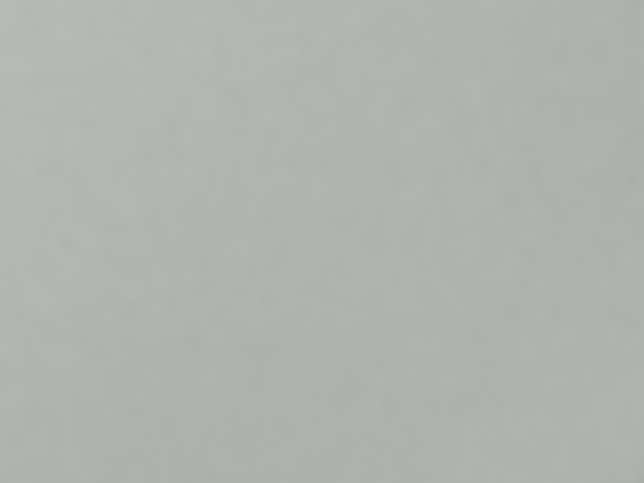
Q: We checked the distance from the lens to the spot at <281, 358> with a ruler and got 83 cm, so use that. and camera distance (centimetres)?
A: 83 cm
